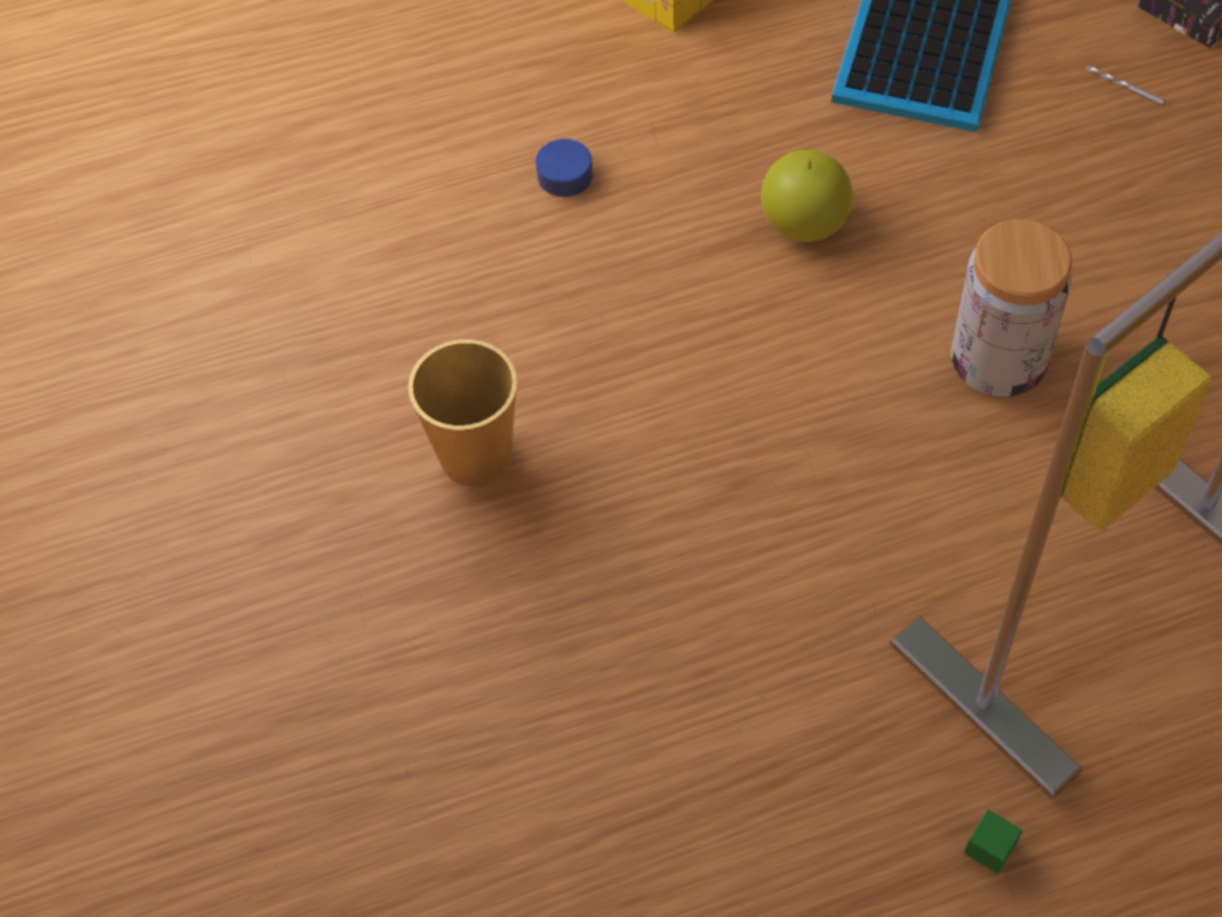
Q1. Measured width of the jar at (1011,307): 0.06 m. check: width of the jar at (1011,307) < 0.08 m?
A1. Yes.

